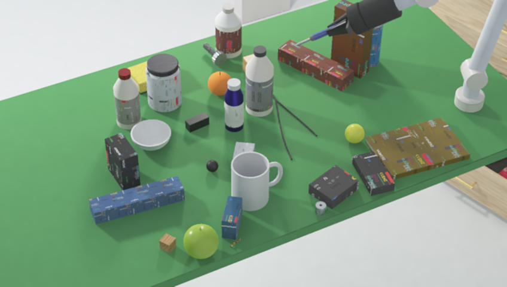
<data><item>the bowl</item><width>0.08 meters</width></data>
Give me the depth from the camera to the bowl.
approximately 2.23 meters
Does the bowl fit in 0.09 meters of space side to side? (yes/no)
yes
